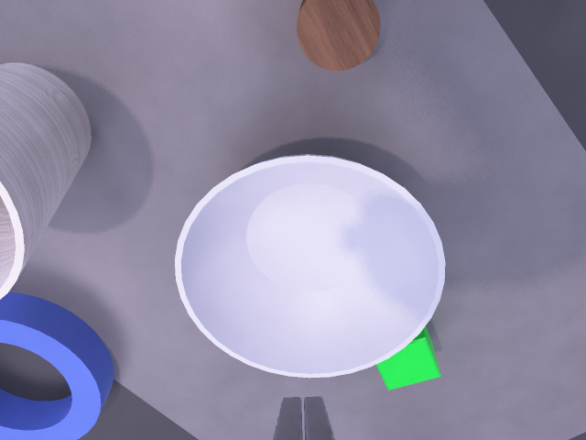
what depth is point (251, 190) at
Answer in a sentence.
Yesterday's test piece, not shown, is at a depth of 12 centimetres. The z-distance from the camera to point (251, 190) is 26.4 centimetres.
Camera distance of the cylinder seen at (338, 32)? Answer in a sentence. In camera coordinates, the cylinder seen at (338, 32) has a depth of 21.1 centimetres.
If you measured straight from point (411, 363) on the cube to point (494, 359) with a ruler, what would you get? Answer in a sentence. Between point (411, 363) on the cube and point (494, 359), the distance is 7.1 centimetres.
